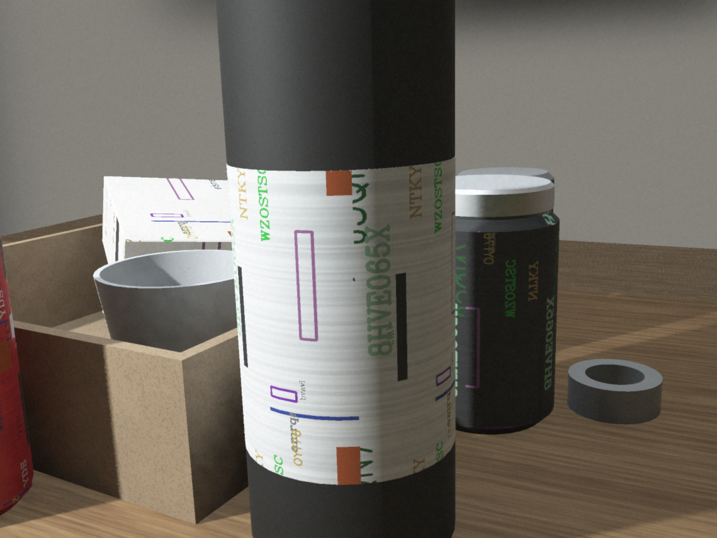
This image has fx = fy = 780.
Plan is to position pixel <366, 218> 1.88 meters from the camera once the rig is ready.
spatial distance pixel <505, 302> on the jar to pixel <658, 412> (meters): 0.117
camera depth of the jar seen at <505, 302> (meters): 0.391
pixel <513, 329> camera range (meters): 0.395
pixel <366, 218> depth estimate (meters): 0.264
